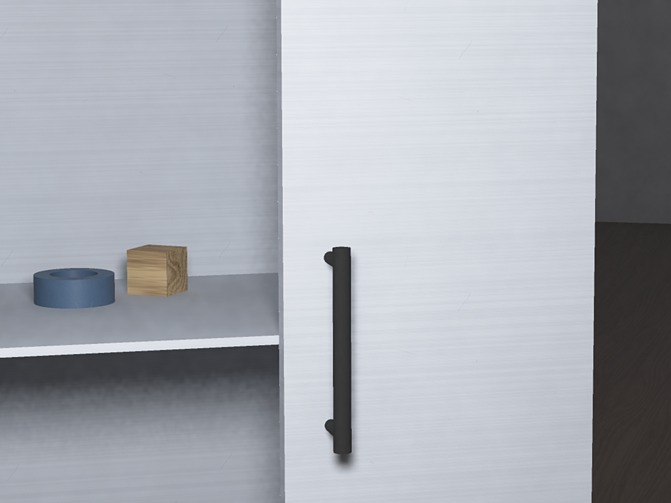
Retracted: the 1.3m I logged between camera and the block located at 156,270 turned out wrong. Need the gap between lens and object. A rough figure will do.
1.5m
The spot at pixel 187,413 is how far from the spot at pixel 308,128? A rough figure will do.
0.4m
